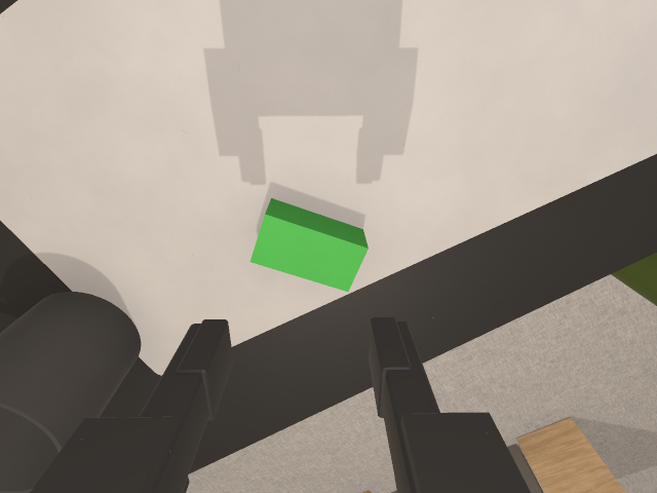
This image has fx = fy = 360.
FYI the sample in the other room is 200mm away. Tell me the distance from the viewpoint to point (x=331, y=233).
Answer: About 221mm.
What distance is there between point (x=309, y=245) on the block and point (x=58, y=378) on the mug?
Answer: The distance is about 169mm.
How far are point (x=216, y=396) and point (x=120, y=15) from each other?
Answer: Roughly 204mm in a straight line.
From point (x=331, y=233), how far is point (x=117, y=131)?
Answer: I'd say 145mm.
